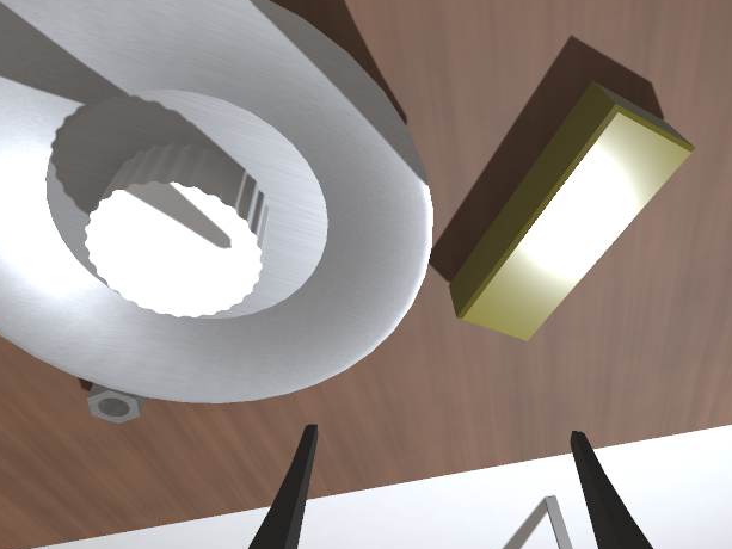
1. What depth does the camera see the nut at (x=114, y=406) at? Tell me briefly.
Somewhere near 25.1cm.
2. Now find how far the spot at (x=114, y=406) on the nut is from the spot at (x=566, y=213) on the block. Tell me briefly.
About 20.4cm apart.
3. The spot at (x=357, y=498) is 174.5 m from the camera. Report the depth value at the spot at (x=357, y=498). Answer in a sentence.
That 174.5 m doesn't fit this picture. I'd estimate 174.5cm.
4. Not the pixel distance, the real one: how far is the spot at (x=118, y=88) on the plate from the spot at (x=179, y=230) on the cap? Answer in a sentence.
My estimate is 4.3cm.
